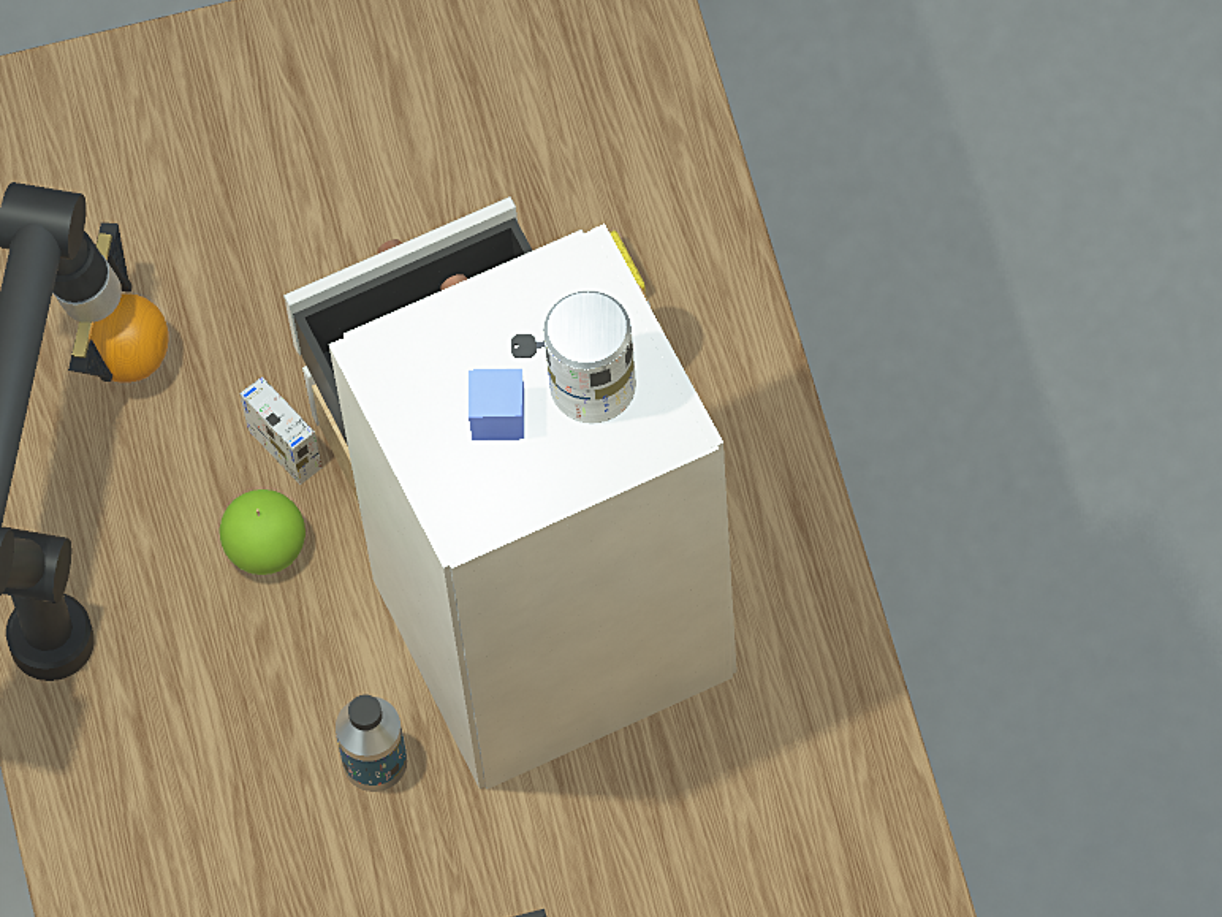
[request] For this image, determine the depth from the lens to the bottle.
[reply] It's roughly 5.26 m from the lens.
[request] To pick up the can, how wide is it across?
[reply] I'd put it at 0.07 m.
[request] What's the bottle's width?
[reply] 0.06 m wide.
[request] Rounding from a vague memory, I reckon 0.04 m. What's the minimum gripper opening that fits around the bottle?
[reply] I'd estimate 0.06 m.
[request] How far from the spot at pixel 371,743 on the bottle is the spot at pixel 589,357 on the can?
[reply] Somewhere around 0.56 m.
